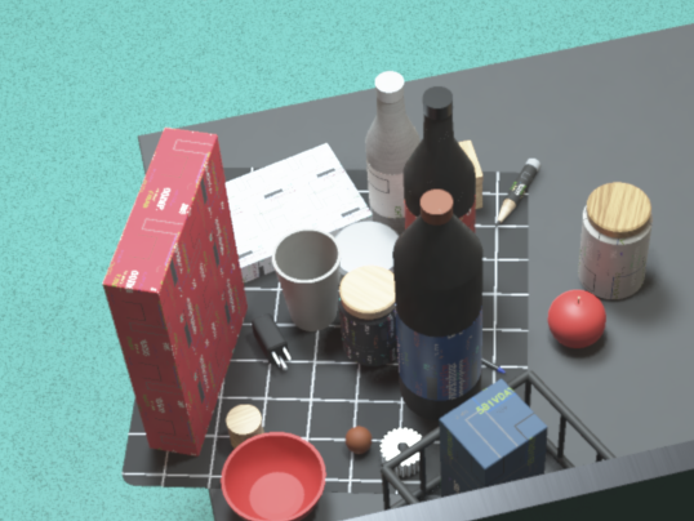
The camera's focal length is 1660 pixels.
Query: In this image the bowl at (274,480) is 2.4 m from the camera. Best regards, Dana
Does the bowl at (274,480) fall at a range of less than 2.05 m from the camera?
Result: No
